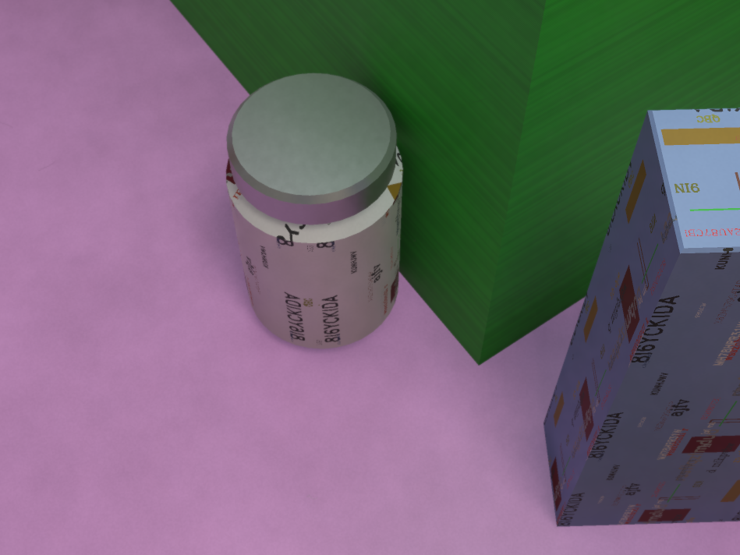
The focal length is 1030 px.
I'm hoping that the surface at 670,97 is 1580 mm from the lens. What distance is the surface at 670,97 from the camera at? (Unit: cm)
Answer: 32.5
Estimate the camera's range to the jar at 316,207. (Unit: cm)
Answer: 32.4
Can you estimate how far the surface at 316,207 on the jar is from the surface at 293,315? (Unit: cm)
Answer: 6.6
